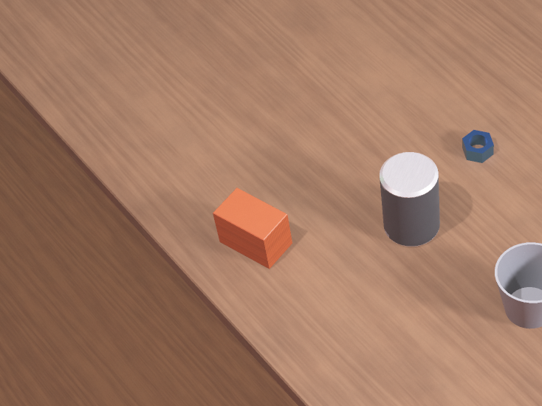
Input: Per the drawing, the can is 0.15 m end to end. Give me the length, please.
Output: 0.15 m.
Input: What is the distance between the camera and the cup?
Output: 2.16 m.
